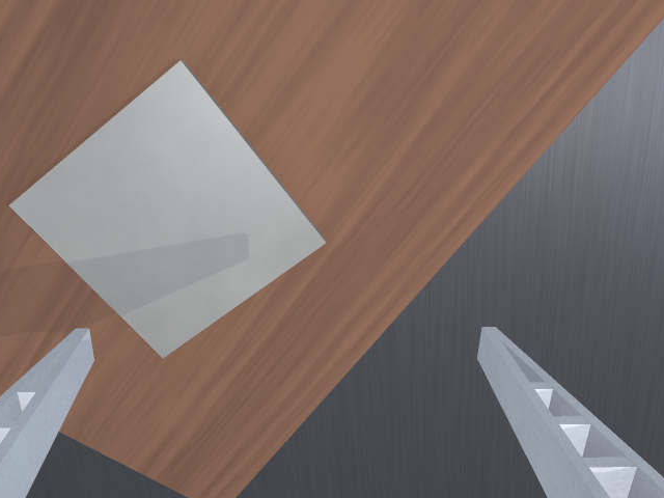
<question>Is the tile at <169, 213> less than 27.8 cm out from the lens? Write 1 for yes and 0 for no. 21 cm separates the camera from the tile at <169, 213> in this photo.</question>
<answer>1.</answer>
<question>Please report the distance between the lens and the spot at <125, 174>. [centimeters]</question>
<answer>20.3 cm.</answer>
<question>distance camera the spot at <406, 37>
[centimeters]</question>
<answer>19.9 cm.</answer>
